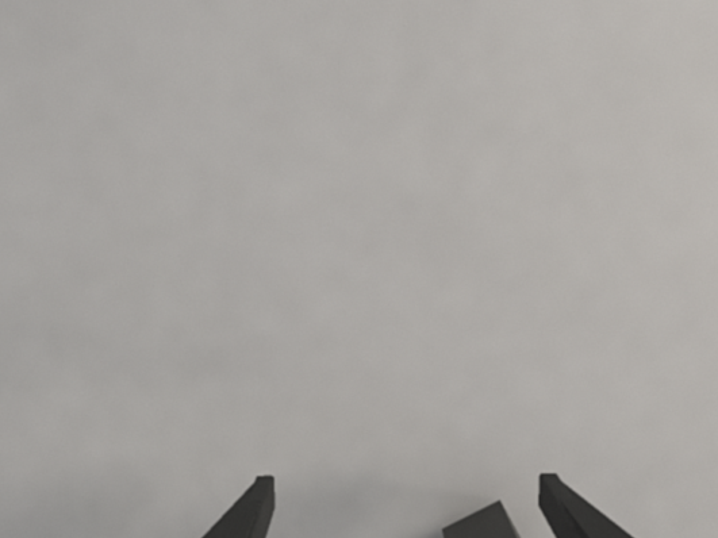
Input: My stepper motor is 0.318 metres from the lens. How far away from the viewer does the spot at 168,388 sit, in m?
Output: 0.194
